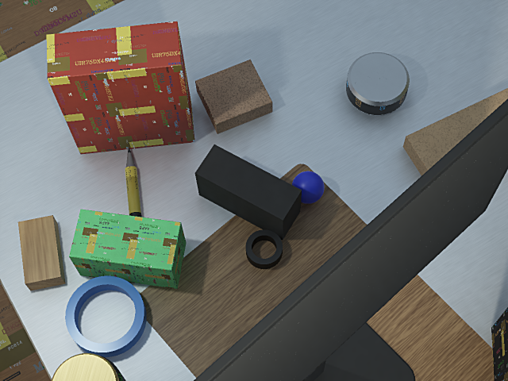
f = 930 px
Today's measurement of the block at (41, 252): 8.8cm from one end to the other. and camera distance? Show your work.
Real span = 8.8 cm (your figure)
Opposite edges: (36, 218), (45, 287)
Apparent span = sqrt((45 - 36)^2 + (287 - 218)^2) = 70 px
Distance from the camera = focal length * real span / apparent span = 930 * 8.8 / 70 = 116.9 cm
